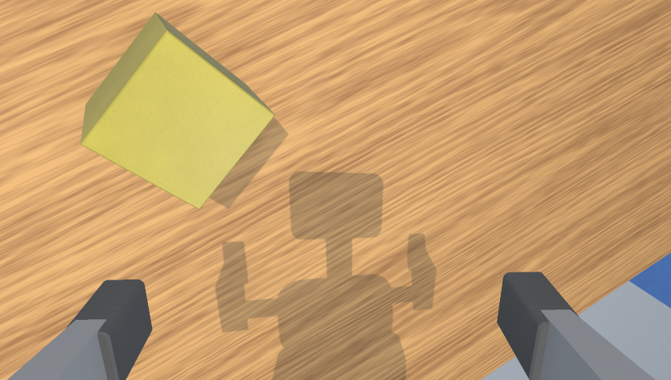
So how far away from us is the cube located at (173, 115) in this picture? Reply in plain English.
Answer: Along the camera's viewing axis, the cube located at (173, 115) is 176 millimetres out.
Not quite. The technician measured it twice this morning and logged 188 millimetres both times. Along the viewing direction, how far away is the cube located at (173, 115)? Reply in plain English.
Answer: The depth of the cube located at (173, 115) is 188 millimetres.
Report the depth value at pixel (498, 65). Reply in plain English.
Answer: Seen from the camera, pixel (498, 65) lies at a depth of 313 millimetres.
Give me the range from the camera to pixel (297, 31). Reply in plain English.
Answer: The distance between the lens and pixel (297, 31) is 249 millimetres.
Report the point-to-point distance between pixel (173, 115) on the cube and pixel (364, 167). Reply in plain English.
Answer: The vector from pixel (173, 115) on the cube to pixel (364, 167) has a length of 145 millimetres.
